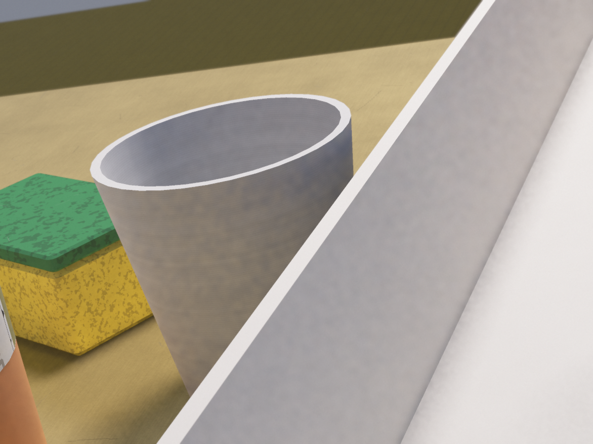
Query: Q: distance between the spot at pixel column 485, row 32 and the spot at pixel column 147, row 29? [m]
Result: about 4.668 m
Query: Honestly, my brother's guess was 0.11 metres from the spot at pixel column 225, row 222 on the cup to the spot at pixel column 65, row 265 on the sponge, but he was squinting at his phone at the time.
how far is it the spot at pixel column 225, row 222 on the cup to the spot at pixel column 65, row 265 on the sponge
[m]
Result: about 0.108 m
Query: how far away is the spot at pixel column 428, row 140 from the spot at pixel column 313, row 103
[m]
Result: about 0.038 m
